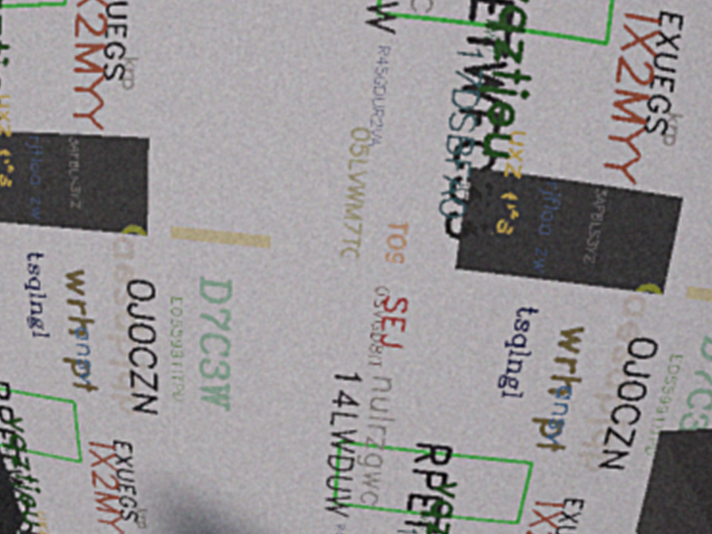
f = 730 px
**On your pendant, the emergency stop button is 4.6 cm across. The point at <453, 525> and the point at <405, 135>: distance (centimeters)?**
about 6.3 centimetres

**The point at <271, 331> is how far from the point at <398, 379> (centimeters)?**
about 2 centimetres

